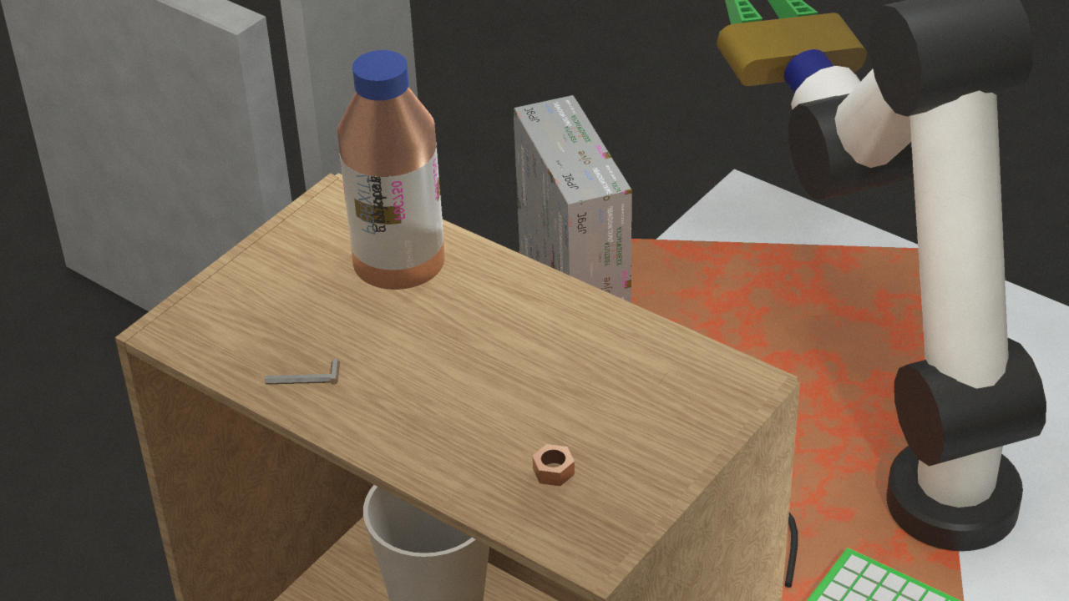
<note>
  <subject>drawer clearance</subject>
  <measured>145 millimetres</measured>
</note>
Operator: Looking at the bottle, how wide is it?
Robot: Around 53 millimetres.
